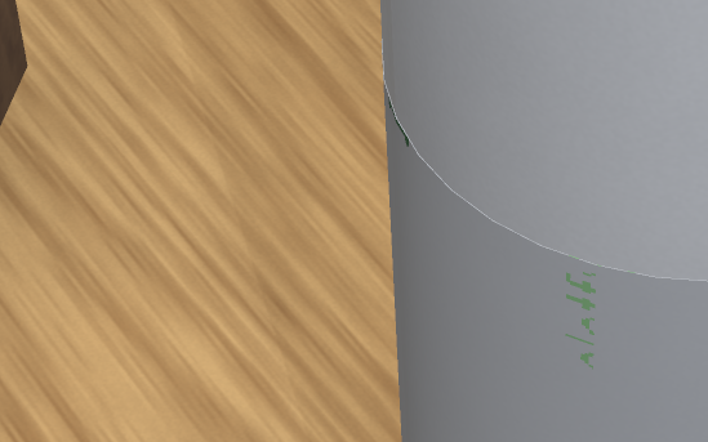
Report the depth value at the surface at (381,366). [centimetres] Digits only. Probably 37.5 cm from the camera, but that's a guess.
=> 47.7
